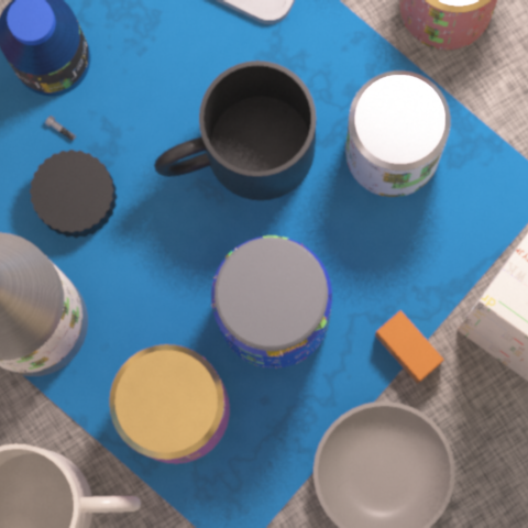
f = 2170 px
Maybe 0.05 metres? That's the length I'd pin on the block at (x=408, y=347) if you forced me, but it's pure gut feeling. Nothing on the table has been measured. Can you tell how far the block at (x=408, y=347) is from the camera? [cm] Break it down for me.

True size ≈ 4.4 cm
Edges: (387, 322), (430, 371)
Size in pixels = sqrt((430 - 387)^2 + (371 - 322)^2) = 65 px
Depth = focal length * true size / size in pixels = 2170 * 4.4 / 65 = 146.9 cm
